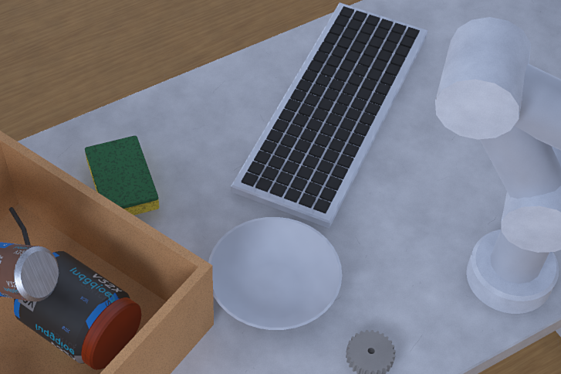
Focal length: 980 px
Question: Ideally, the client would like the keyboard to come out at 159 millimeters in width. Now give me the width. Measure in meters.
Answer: 0.13 m

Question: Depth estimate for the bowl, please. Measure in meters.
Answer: 1.135 m

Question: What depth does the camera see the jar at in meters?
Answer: 0.98 m

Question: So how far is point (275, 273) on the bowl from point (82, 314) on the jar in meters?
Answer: 0.255 m

